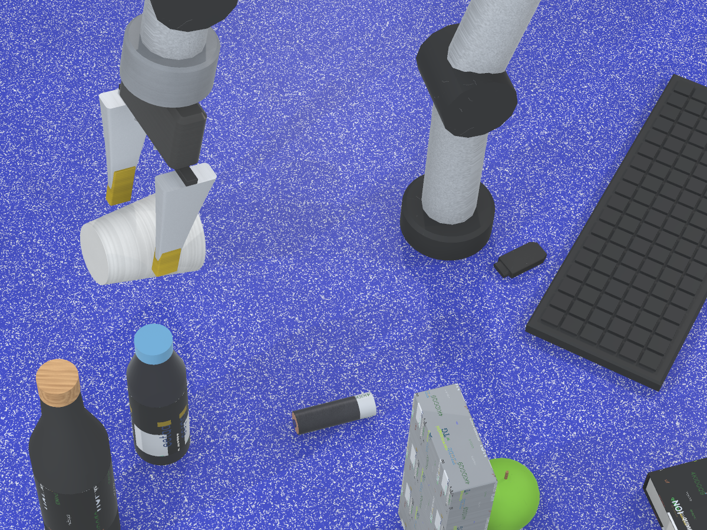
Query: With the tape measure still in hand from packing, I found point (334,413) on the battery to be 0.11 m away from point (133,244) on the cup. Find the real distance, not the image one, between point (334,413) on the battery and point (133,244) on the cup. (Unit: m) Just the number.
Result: 0.11
